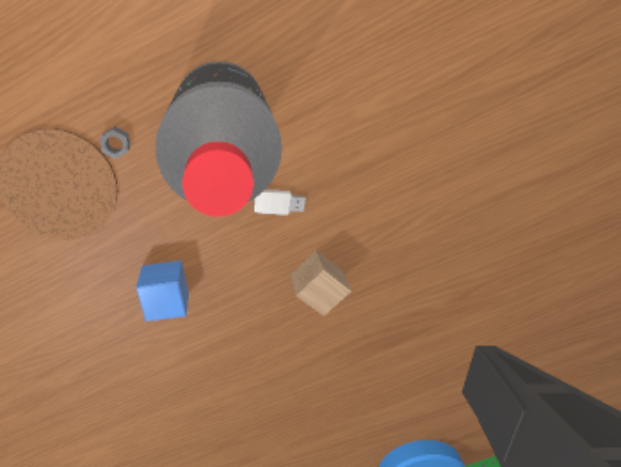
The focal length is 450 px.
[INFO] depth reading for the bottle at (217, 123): 0.2 meters.
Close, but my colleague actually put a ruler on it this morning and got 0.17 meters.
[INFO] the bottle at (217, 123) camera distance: 0.17 meters.
